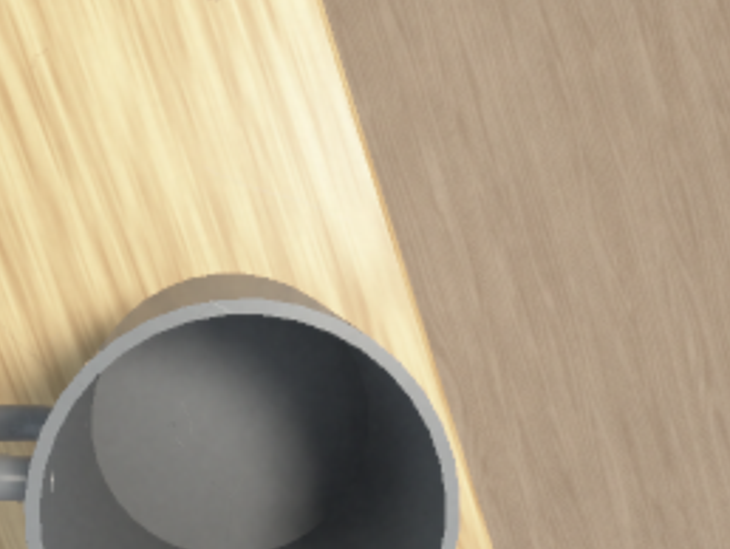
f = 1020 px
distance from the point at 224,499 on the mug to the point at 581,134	913 millimetres
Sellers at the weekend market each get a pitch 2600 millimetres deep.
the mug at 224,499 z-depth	295 millimetres
